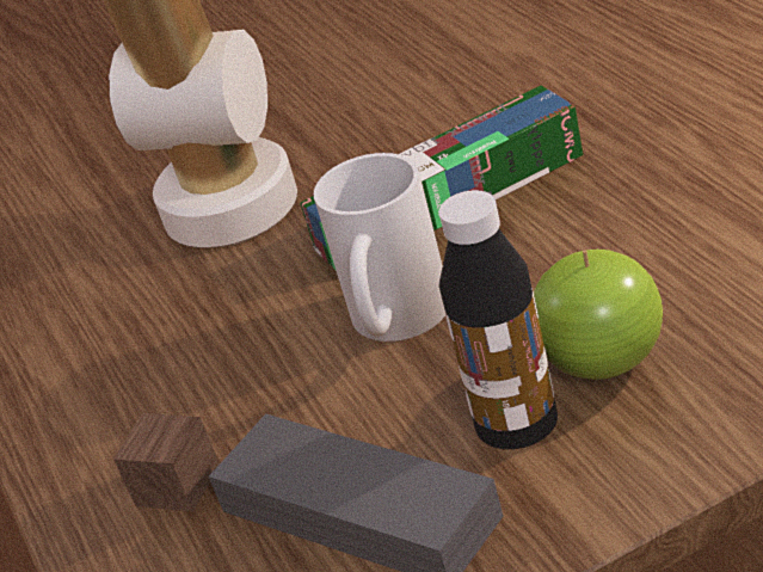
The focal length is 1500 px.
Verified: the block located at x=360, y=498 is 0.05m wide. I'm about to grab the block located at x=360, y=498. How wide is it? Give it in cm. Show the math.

True size = 5.0 cm (as stated)
There's nothing to calculate: the width is 5.0 cm.
